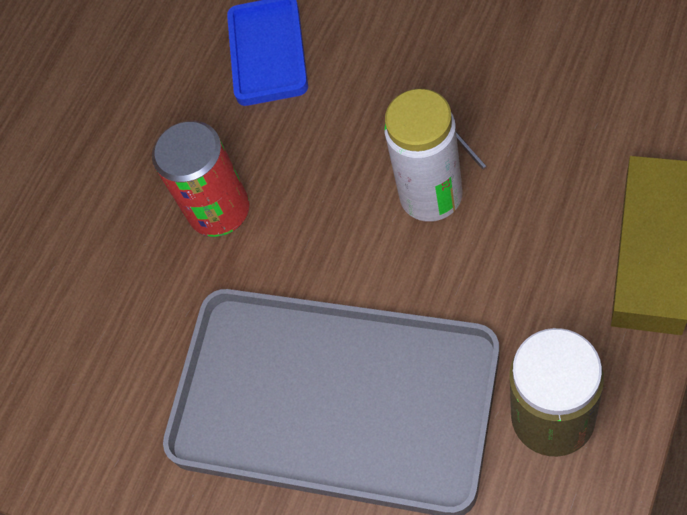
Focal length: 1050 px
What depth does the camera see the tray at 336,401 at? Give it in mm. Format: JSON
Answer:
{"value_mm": 970}
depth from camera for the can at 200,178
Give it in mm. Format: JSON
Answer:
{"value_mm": 963}
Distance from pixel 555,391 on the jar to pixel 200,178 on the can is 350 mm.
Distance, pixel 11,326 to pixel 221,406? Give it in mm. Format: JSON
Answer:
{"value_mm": 226}
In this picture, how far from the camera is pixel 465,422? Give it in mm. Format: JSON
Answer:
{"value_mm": 879}
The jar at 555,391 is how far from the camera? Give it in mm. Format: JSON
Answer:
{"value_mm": 754}
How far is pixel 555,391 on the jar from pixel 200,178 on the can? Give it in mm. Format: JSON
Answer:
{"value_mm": 350}
